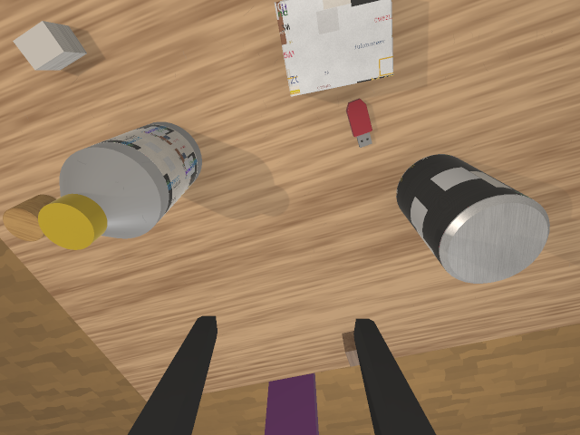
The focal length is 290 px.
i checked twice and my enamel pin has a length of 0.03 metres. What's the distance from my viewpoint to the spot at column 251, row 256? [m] ~0.34 metres
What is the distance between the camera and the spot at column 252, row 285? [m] ~0.36 metres
